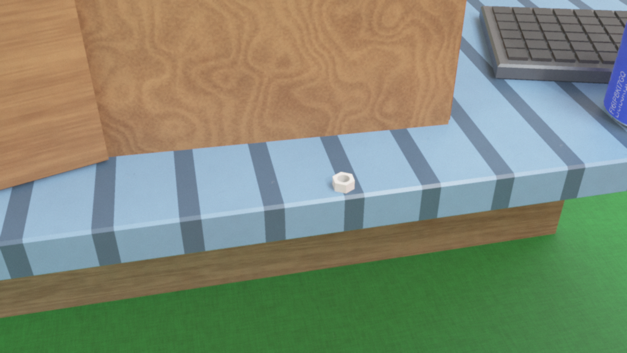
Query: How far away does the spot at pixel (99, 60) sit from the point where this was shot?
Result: 41.9 centimetres
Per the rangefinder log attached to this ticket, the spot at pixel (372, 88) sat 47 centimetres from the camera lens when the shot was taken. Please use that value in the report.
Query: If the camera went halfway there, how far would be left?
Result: 23.5 centimetres
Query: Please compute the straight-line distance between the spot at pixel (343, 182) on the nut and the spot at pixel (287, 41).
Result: 10 centimetres
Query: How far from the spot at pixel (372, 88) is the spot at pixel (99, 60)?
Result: 18.4 centimetres
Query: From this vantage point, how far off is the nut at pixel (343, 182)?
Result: 42.8 centimetres
